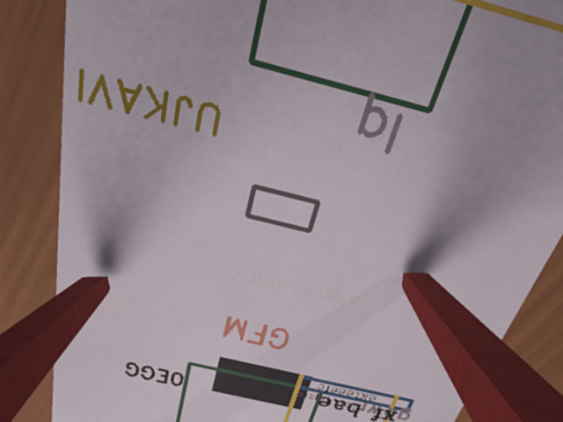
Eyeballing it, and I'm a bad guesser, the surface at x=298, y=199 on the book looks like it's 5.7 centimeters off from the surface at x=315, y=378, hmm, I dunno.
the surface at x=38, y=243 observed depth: 13.2 centimeters
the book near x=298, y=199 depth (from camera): 9.1 centimeters
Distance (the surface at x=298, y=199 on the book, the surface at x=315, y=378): 6.5 centimeters
